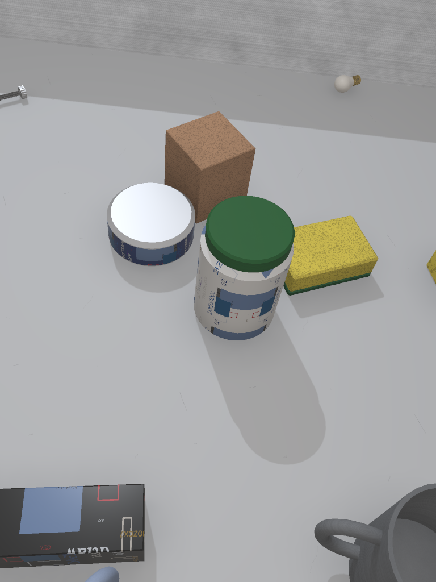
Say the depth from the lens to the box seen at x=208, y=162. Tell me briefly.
Close to 53.8 centimetres.

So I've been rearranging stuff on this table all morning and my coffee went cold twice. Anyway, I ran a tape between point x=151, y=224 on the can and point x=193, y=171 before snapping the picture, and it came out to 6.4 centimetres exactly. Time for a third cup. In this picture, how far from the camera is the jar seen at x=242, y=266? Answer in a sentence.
The camera is 42.6 centimetres from the jar seen at x=242, y=266.

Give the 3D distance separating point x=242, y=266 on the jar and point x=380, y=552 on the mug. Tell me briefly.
Straight line: 21 centimetres.

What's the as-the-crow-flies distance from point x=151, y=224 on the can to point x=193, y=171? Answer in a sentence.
That's given as 6.4 centimetres.

